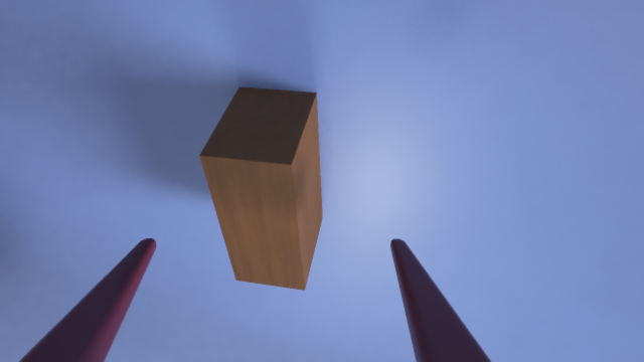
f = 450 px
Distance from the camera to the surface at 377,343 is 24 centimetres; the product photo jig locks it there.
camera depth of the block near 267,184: 12 centimetres
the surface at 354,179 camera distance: 15.9 centimetres
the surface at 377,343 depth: 24 centimetres
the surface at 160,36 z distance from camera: 13.3 centimetres
